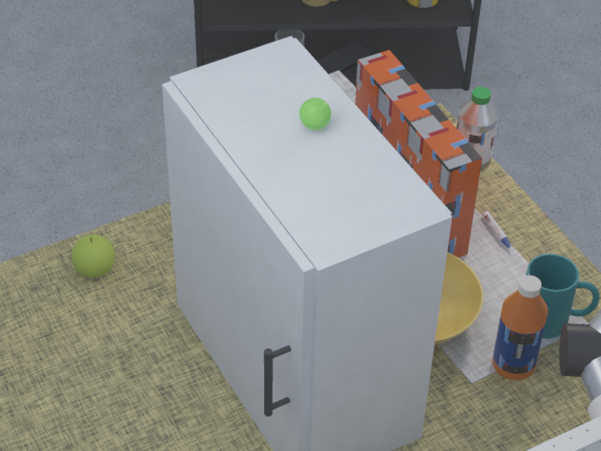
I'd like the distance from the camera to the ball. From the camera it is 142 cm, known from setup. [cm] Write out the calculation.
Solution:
Distance from the camera = 142.0 cm (your figure)
So the depth is 142.0 cm.
